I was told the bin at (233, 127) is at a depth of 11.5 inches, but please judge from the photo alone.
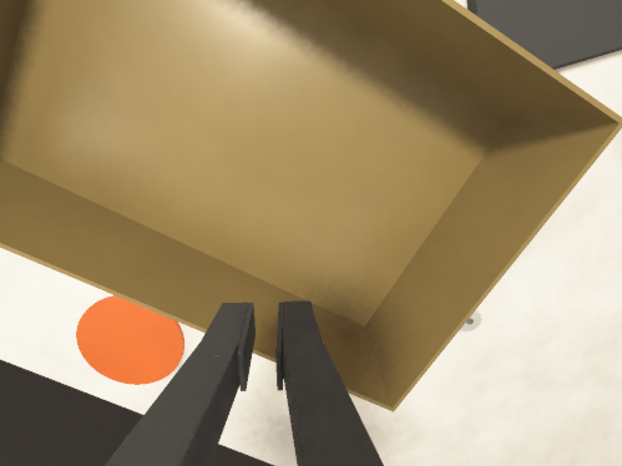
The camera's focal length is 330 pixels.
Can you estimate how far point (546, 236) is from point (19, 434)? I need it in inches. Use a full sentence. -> Going straight from point (19, 434) to point (546, 236) covers 25.9 inches.
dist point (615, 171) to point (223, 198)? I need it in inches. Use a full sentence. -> Measured in 3D, the distance from point (615, 171) to point (223, 198) is 11.3 inches.
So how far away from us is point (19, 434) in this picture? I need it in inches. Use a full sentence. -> Point (19, 434) sits 17.2 inches from the camera.
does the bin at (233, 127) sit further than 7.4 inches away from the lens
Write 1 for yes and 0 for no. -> 1
